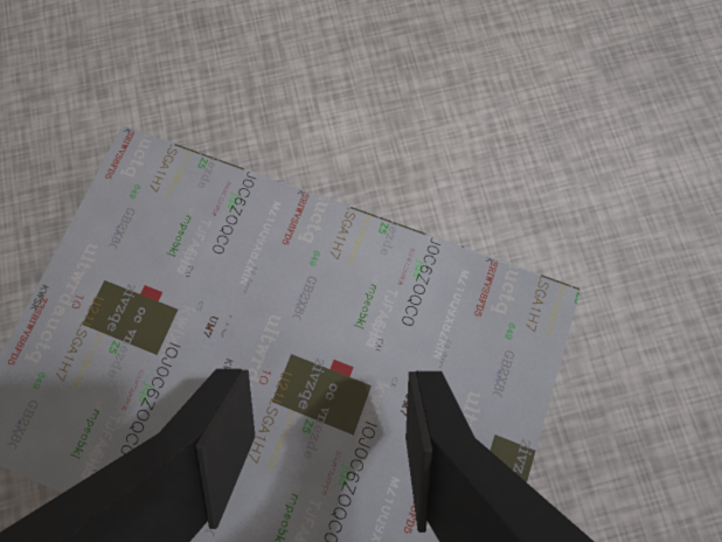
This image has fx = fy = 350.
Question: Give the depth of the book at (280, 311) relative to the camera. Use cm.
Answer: 12.1 cm

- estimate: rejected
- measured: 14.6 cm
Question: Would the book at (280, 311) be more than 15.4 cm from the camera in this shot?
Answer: no

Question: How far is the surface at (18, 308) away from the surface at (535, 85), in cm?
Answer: 27 cm

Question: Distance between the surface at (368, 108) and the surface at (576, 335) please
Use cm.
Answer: 14.5 cm

